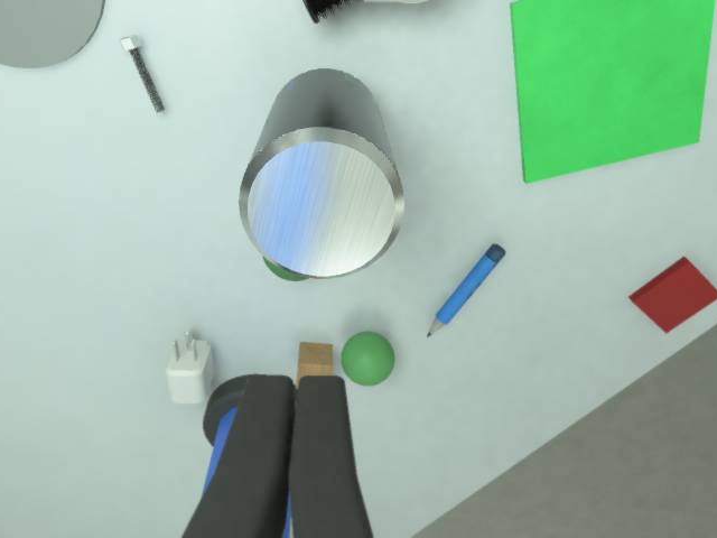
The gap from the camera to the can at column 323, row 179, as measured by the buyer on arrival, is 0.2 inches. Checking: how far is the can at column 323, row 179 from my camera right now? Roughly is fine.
I think there's been a mix-up: it looks like 8 inches, not 0.2 inches.
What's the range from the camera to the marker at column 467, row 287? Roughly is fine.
Roughly 14 inches from the viewpoint.
